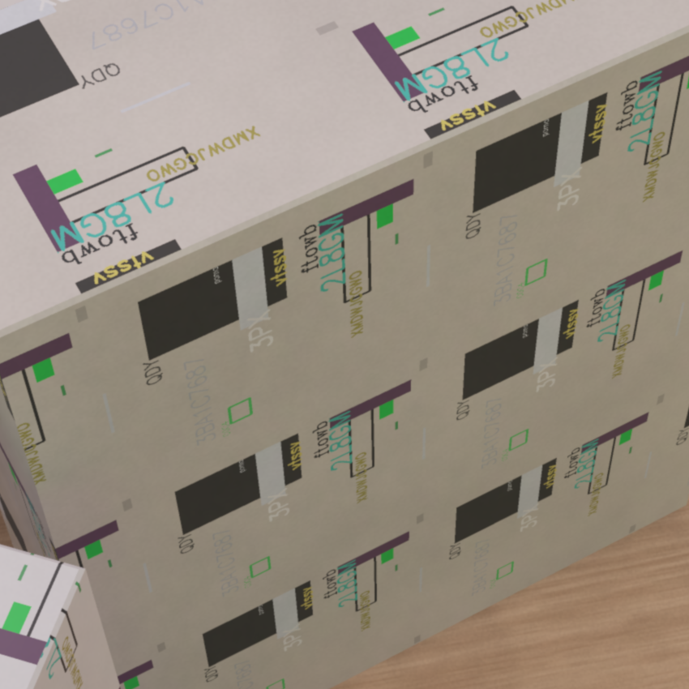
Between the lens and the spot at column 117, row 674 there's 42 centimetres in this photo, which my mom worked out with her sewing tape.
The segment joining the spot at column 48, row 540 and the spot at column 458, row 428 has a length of 9 centimetres.
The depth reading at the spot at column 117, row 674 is 42 centimetres.
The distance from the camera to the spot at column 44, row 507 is 35 centimetres.
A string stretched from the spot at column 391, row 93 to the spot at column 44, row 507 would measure 10 centimetres.
